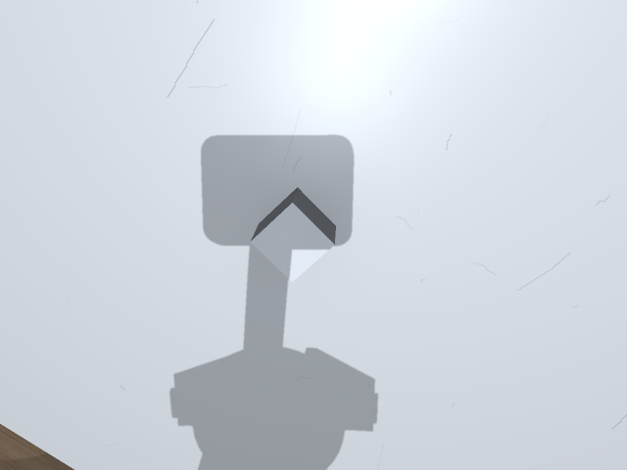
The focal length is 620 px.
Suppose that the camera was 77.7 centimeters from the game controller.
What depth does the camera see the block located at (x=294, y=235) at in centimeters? 27.6 centimetres
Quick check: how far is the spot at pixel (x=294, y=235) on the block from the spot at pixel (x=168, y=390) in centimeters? 12.7 centimetres
